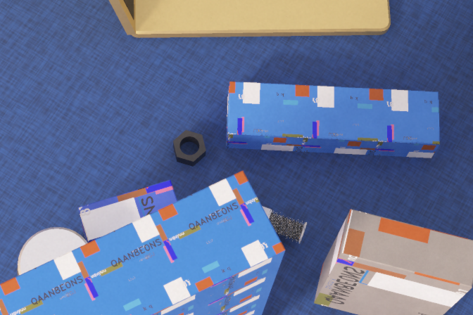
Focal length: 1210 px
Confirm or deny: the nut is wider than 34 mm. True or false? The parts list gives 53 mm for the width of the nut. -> true
